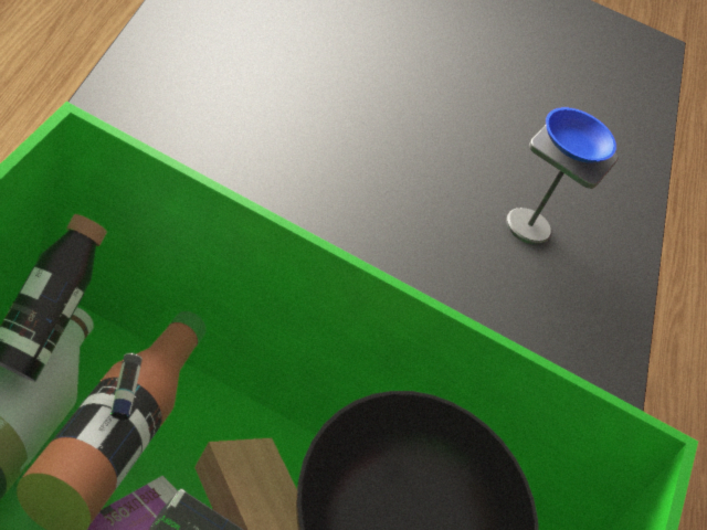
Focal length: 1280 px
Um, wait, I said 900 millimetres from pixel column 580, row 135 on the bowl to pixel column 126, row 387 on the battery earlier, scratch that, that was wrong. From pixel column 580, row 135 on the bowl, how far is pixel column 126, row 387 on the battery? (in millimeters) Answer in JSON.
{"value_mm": 687}
